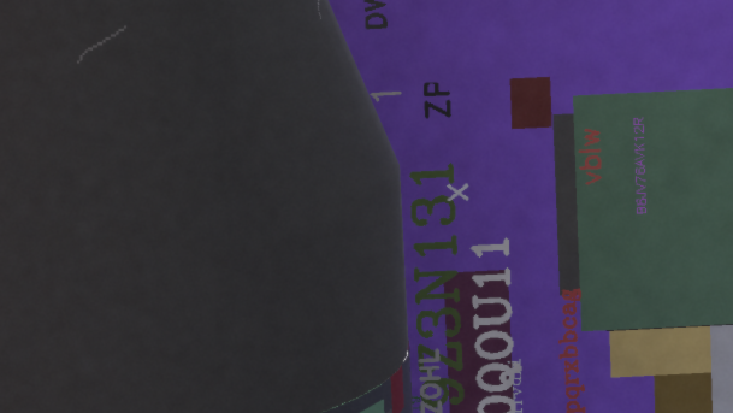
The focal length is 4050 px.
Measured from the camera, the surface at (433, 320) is 55 cm away.
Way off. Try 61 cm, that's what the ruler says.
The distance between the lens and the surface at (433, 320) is 61 cm.
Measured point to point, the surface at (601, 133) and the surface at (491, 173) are 2 cm apart.
